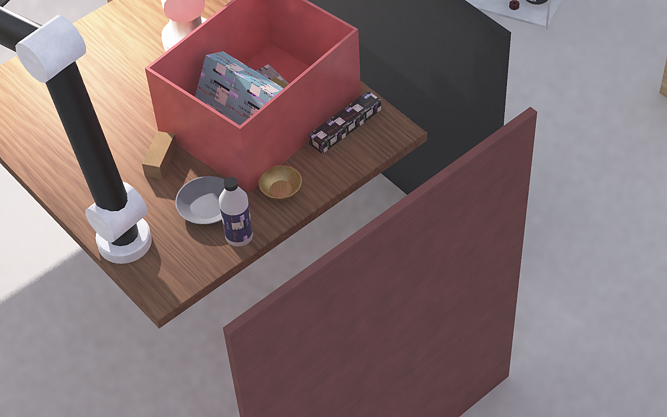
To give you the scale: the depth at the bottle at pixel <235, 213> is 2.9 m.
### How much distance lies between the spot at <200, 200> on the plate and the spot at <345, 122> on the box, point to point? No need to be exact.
0.4 m

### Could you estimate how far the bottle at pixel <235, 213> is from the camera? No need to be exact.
2.9 m

